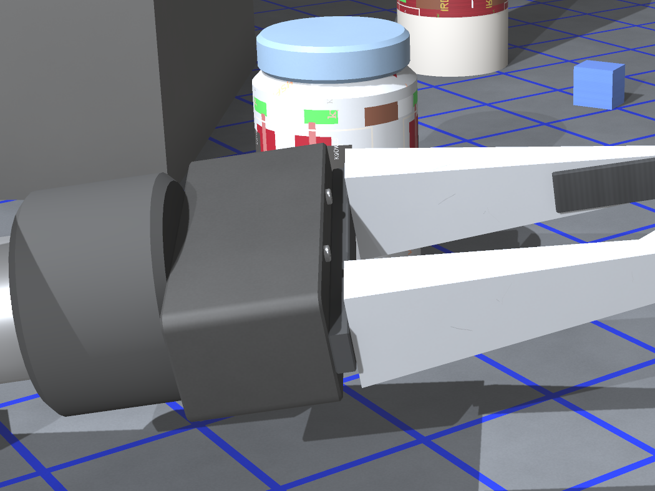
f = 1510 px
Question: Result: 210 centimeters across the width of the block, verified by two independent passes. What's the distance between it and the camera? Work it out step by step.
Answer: 210 centimeters can't be right, so I'll go by the picture.
Real span ≈ 3.1 cm
Endpoints: (573, 83), (623, 86)
Span in the image = sqrt((623 - 573)^2 + (86 - 83)^2) = 50 px
Distance from the camera = focal length * real span / span in the image = 1510 * 3.1 / 50 = 93.6 cm
